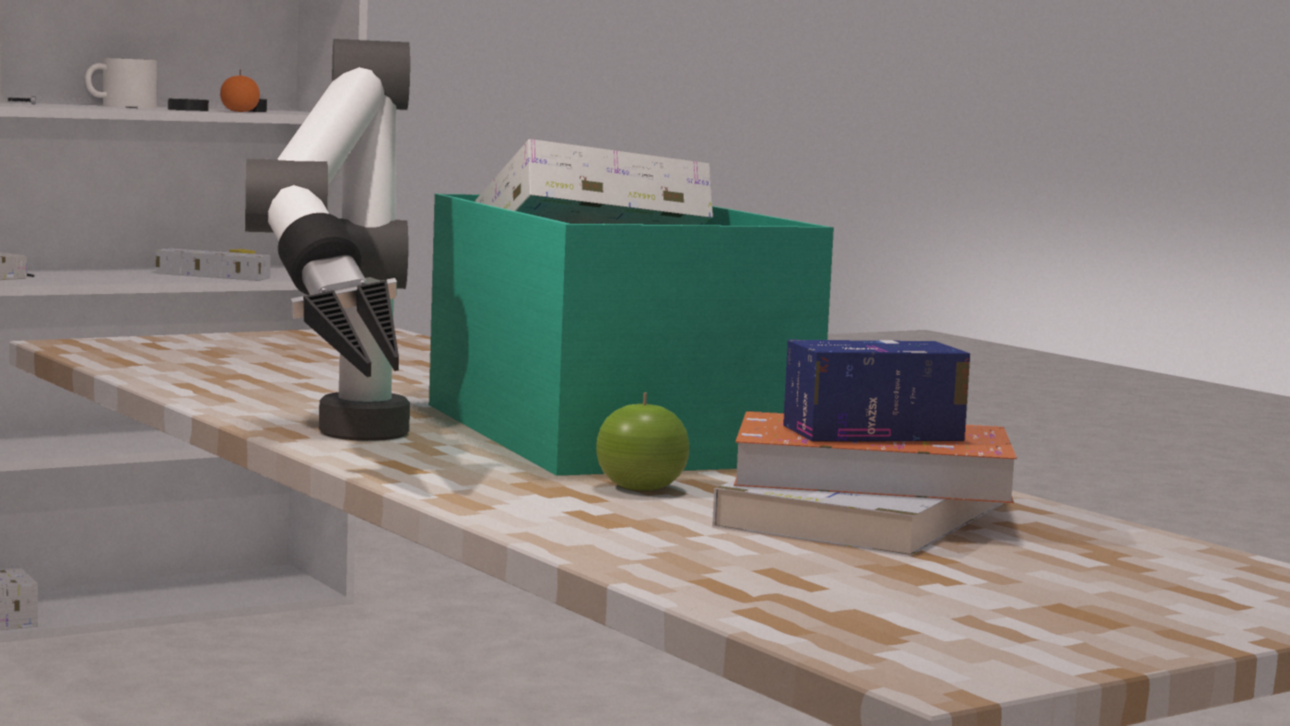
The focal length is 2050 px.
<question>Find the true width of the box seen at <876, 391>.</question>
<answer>0.08 meters</answer>
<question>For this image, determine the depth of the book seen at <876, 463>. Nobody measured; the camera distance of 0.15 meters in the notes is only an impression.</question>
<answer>1.6 meters</answer>
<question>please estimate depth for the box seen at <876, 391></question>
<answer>1.63 meters</answer>
